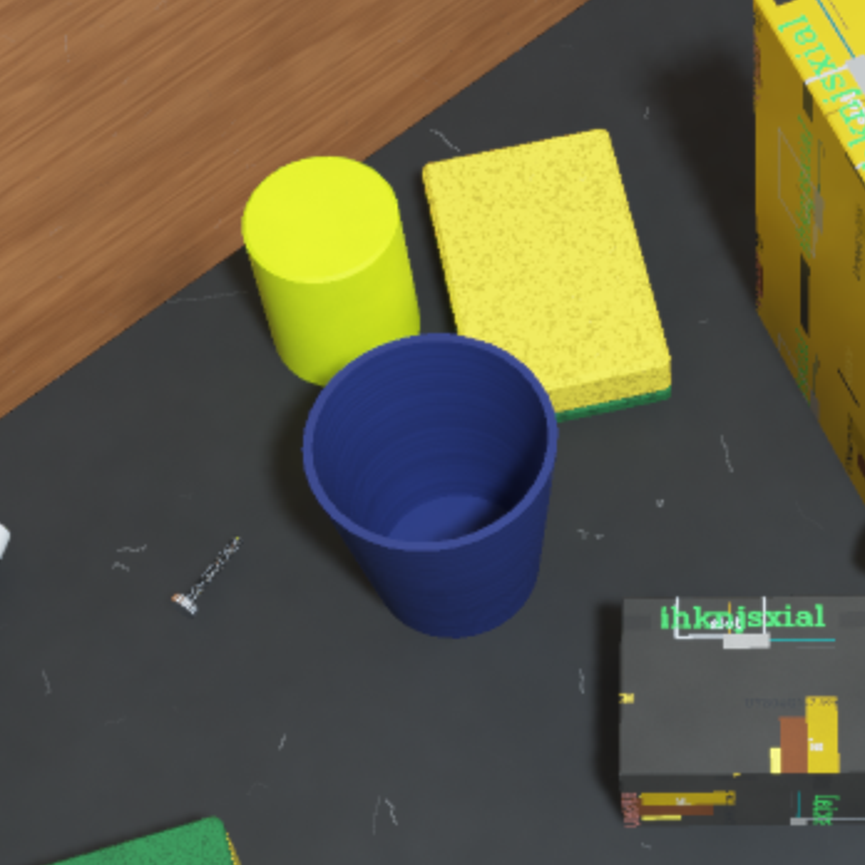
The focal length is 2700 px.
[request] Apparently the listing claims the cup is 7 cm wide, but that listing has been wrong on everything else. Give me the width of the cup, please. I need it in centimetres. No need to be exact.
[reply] 8 cm
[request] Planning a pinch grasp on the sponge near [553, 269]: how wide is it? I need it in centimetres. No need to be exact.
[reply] 7 cm
